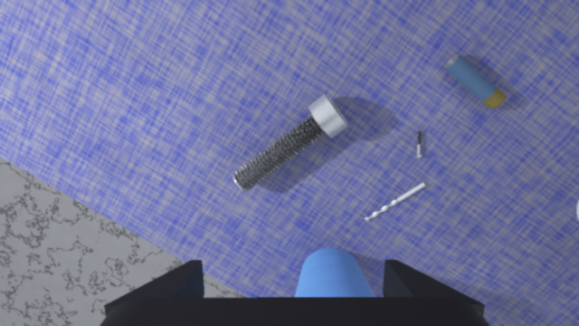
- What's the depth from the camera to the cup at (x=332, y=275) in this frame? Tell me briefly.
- Roughly 270 mm from the viewpoint.
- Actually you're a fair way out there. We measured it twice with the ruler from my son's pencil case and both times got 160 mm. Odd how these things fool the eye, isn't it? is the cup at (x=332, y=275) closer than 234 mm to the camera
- yes
